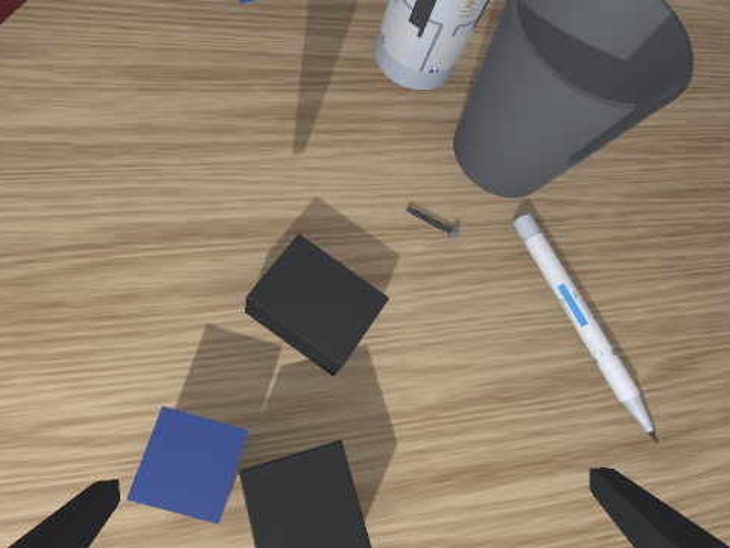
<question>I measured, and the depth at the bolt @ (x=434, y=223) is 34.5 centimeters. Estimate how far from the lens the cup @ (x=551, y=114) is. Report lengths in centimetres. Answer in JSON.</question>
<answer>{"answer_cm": 28}</answer>
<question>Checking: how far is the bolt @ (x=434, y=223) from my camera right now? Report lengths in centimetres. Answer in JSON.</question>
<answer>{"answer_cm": 34.5}</answer>
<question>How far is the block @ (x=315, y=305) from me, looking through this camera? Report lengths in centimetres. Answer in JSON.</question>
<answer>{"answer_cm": 28.1}</answer>
